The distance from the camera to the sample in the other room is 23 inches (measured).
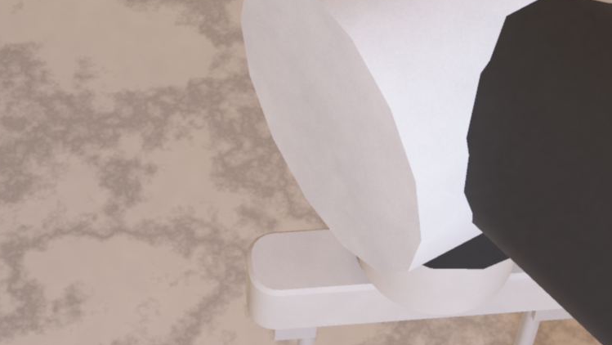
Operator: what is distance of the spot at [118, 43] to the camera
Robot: Roughly 78.7 inches.
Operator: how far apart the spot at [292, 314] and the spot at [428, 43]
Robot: Roughly 7.4 inches.
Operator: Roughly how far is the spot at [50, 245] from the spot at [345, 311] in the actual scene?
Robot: Roughly 45.3 inches.
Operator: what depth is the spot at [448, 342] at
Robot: Roughly 69.4 inches.
